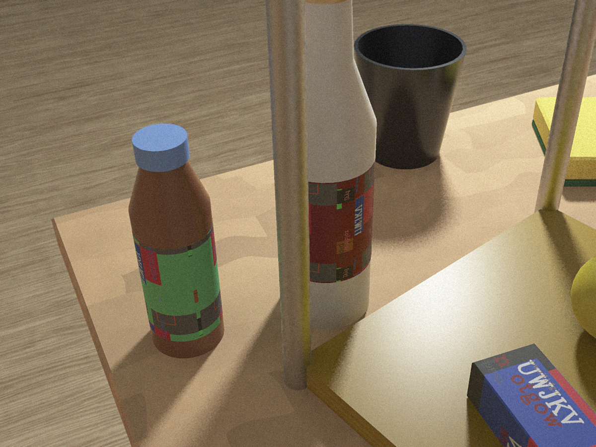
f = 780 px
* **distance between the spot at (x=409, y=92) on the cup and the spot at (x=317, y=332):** 21.5cm
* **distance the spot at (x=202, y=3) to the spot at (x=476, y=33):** 93.5cm
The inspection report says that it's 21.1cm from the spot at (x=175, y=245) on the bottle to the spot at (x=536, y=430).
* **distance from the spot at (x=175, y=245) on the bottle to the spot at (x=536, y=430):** 21.1cm
